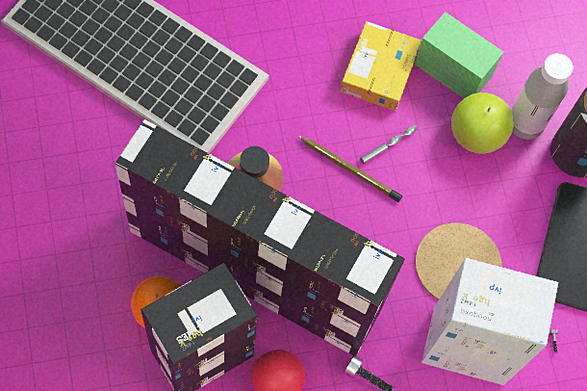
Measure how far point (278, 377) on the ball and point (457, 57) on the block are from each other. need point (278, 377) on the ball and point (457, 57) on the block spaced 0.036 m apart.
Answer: 0.422 m
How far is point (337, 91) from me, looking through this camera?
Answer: 1.371 m
